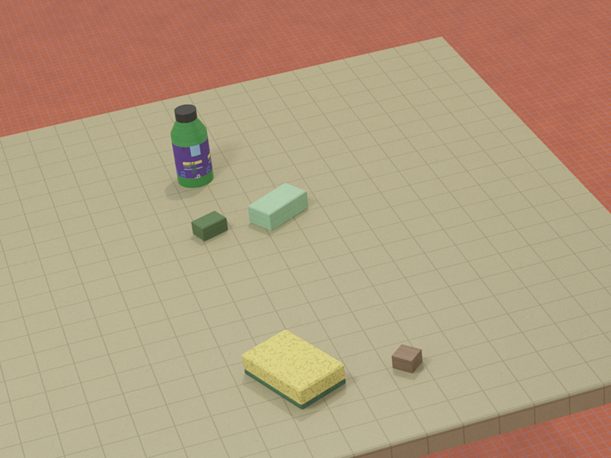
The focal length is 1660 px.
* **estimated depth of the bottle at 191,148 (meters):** 2.24
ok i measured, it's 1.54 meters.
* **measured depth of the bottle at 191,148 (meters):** 1.54
